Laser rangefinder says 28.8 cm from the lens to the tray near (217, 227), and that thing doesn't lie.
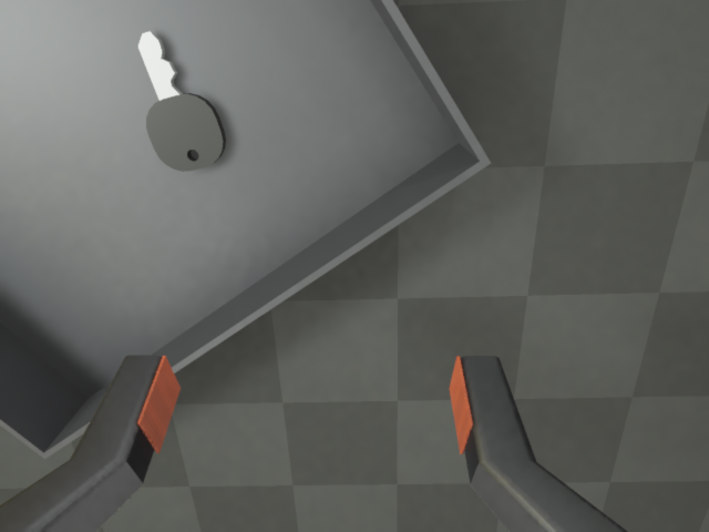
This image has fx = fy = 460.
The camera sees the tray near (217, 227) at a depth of 28.8 cm.
